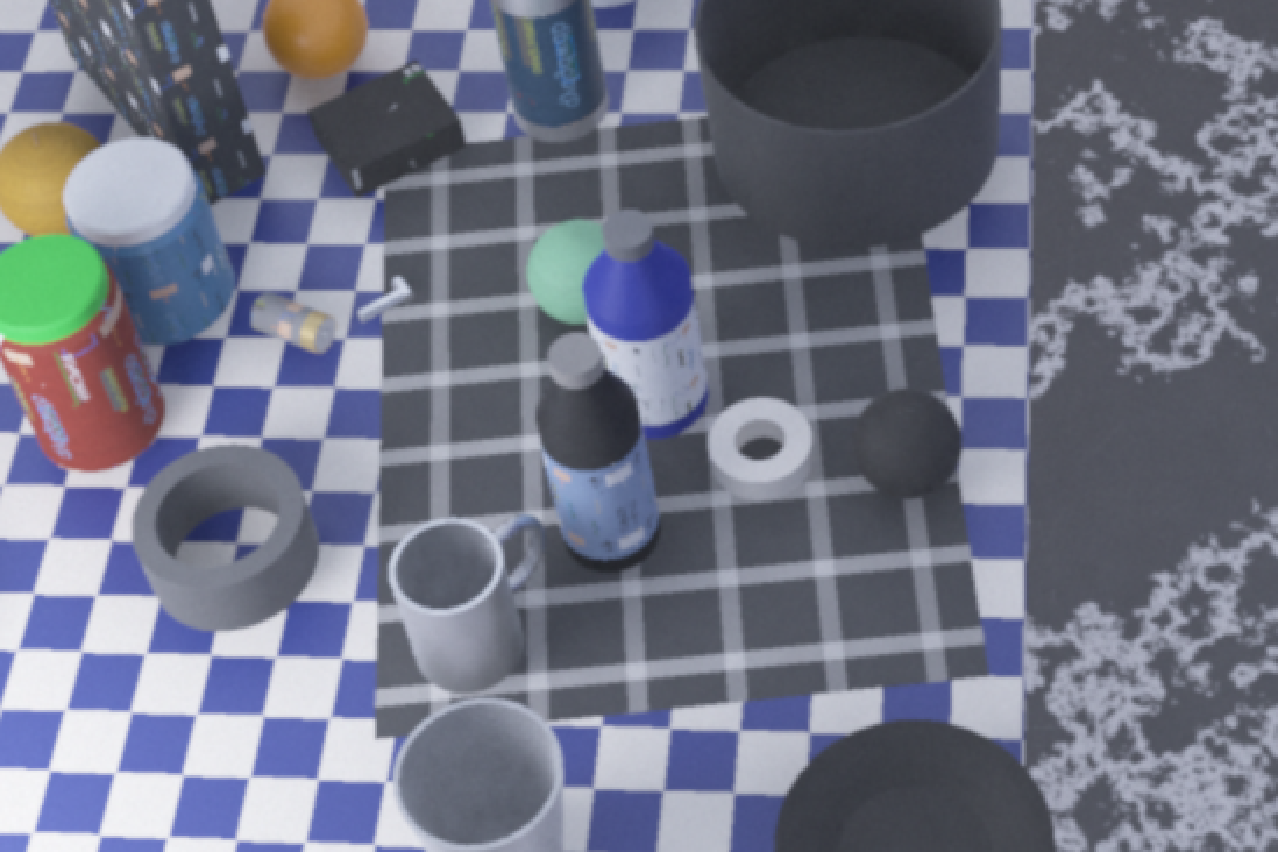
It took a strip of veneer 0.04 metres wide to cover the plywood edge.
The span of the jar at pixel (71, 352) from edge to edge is 0.08 metres.
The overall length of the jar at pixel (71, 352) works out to 0.16 metres.
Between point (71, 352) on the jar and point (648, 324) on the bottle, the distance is 0.35 metres.
